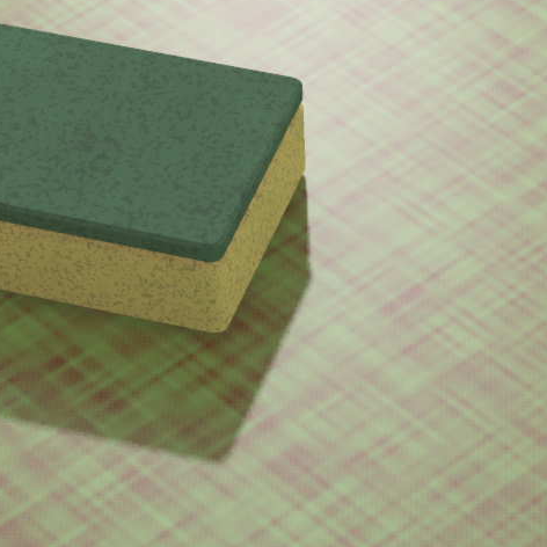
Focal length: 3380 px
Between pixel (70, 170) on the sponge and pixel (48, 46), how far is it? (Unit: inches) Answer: 2 in.
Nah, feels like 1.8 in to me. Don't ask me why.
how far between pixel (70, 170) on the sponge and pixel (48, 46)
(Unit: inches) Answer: 2 in.
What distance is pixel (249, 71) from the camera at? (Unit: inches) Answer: 33.6 in.
